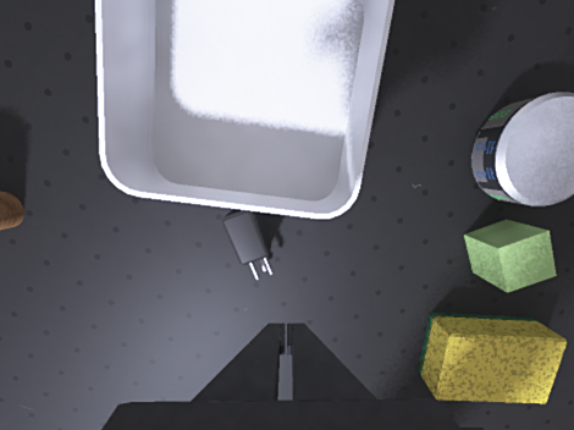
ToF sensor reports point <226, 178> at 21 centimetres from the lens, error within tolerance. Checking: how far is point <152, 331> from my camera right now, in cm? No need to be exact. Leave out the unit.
24
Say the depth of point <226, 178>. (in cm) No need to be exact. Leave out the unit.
21
